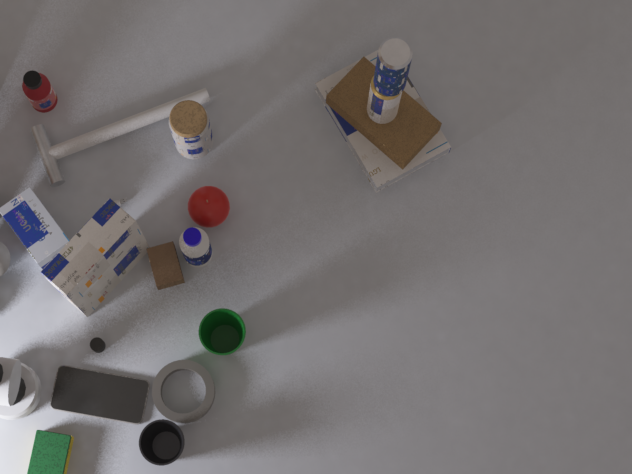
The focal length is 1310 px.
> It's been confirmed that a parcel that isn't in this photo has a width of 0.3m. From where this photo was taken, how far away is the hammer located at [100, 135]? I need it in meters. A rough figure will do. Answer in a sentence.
Along the camera's viewing axis, the hammer located at [100, 135] is 2.3m out.
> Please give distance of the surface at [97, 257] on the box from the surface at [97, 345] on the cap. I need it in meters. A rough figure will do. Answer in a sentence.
A string stretched from the surface at [97, 257] on the box to the surface at [97, 345] on the cap would measure 0.2m.
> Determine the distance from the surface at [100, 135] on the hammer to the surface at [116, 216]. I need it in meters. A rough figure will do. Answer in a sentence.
Between the surface at [100, 135] on the hammer and the surface at [116, 216], the distance is 0.3m.
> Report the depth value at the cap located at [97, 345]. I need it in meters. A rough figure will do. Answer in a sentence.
The scene depth at the cap located at [97, 345] is 2.2m.
